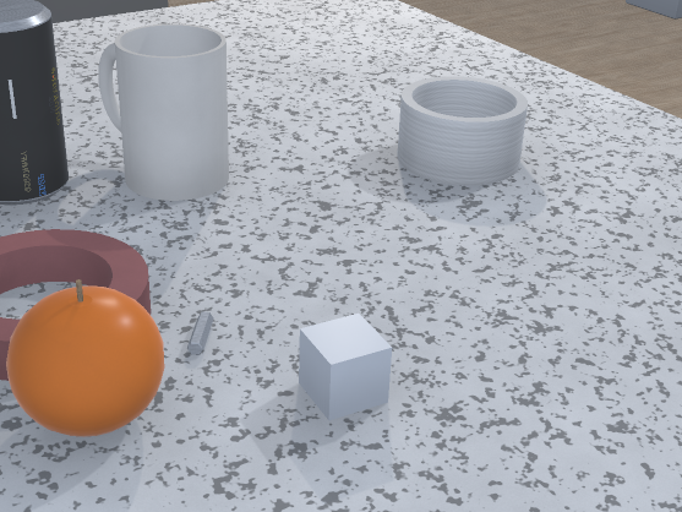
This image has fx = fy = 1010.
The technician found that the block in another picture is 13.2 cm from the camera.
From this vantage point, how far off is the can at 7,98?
The z-distance from the camera to the can at 7,98 is 62.1 cm.
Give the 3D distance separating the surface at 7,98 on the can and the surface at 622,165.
Measured in 3D, the distance from the surface at 7,98 on the can to the surface at 622,165 is 43.7 cm.
